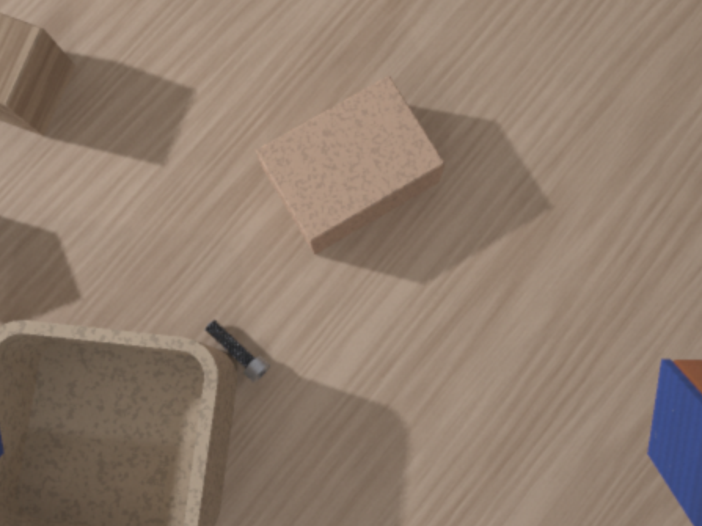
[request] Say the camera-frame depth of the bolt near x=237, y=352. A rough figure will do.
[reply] About 38 centimeters.
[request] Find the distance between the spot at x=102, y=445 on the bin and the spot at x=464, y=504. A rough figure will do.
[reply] About 19 centimeters.
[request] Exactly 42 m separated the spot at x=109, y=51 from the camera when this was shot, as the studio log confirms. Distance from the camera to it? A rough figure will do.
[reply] That 42 m doesn't fit this picture. I'd estimate 42 centimeters.
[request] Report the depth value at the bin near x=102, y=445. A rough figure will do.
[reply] About 38 centimeters.
